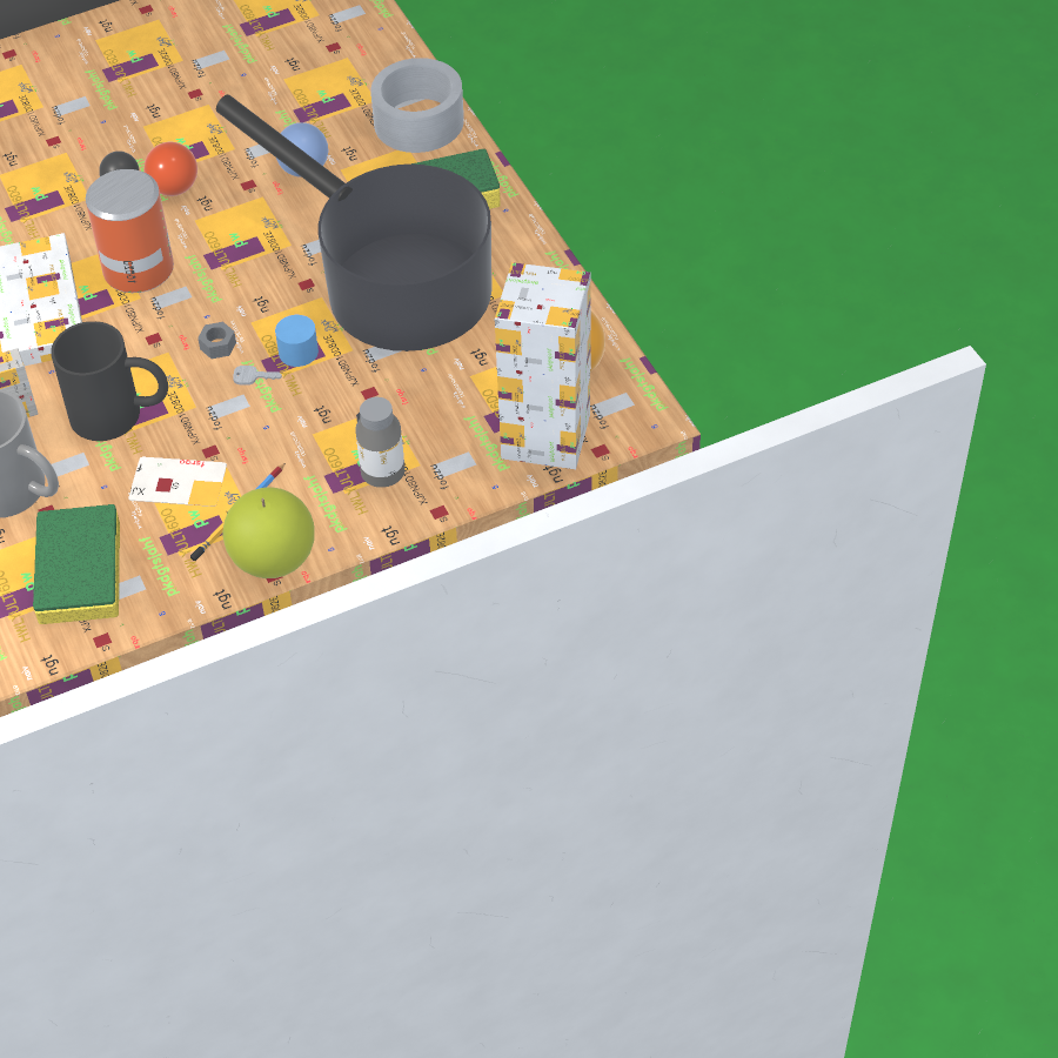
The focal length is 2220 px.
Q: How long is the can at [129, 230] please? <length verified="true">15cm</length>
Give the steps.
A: Actual span ≈ 15.0 cm (from the question)
So the length is 15.0 cm.
